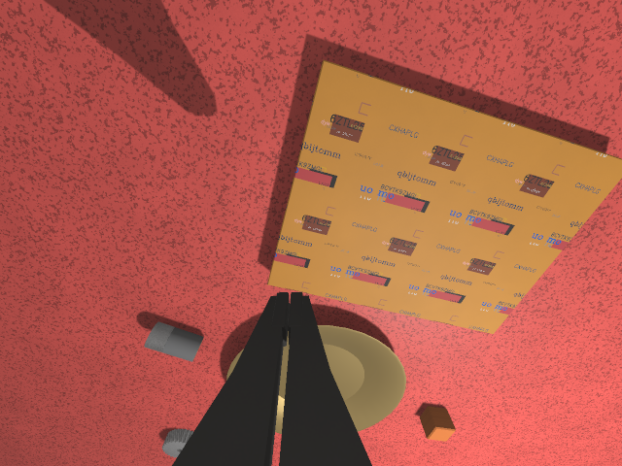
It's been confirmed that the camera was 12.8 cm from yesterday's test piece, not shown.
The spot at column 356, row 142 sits 17.5 cm from the camera.
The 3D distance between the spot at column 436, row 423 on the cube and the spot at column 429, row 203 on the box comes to 30.2 cm.
